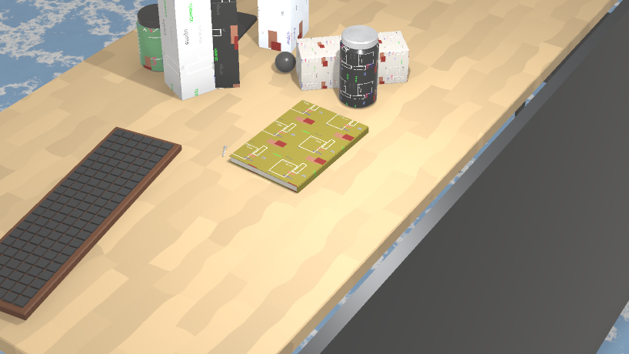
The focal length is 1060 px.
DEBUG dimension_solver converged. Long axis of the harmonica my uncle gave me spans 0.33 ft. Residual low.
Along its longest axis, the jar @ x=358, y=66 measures 0.5 ft.
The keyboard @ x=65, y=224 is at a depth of 5.3 ft.
